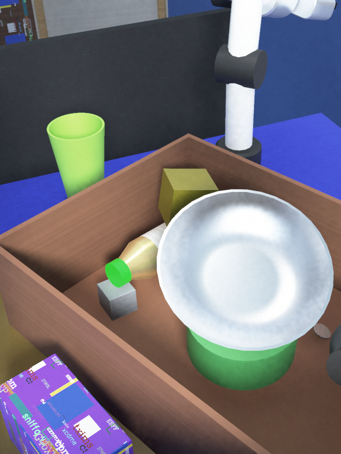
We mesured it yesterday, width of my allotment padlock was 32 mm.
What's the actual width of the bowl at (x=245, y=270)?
164 mm
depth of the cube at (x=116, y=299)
687 mm
